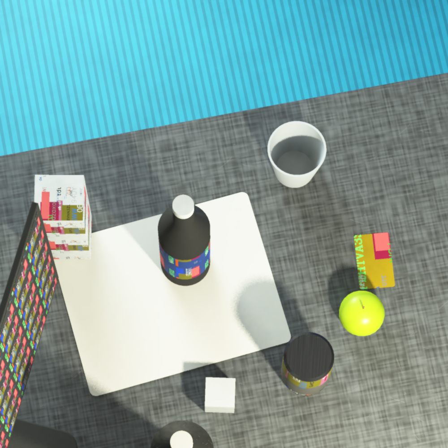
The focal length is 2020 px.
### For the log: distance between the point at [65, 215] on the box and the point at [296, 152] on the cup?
1.4 feet.

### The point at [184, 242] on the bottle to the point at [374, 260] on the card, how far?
1.2 feet.

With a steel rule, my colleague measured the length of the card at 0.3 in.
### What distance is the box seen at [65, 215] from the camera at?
9.5 feet.

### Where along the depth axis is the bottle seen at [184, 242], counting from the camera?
9.4 feet.

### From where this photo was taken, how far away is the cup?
10.3 feet.

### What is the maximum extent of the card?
About 0.3 feet, going by the photo. Is 0.3 in a typo?

